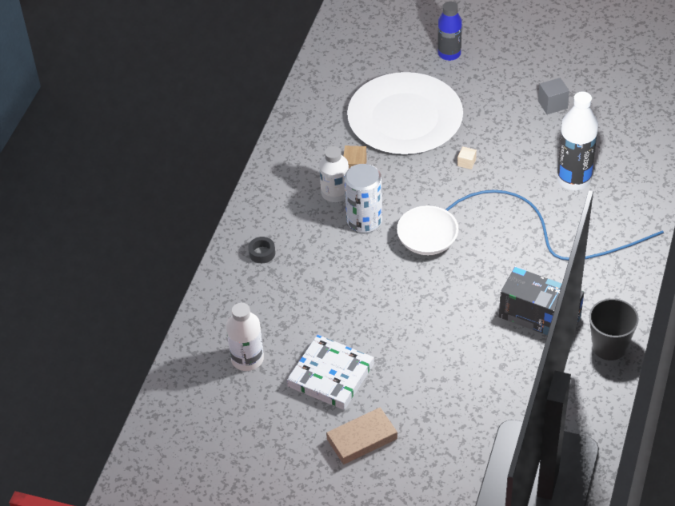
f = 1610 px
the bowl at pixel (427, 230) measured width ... 11 centimeters
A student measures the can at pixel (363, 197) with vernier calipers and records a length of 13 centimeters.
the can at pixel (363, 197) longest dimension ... 13 centimeters
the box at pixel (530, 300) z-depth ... 276 centimeters
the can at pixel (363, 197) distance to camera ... 288 centimeters
